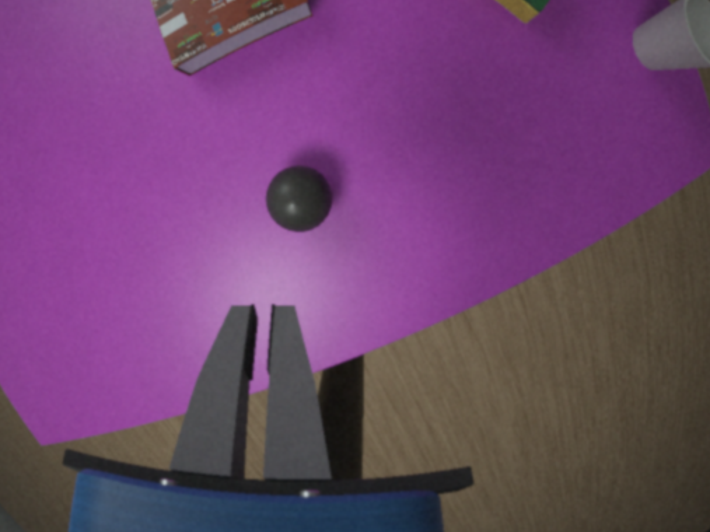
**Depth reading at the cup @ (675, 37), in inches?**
The cup @ (675, 37) sits about 8 in away.

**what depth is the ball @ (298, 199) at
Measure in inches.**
About 10.9 in from the camera.

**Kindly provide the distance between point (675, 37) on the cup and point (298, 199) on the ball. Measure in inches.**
About 15.3 in, straight-line.

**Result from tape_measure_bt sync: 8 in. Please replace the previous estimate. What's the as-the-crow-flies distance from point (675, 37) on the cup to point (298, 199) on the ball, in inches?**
Based on your figure, 8 in.

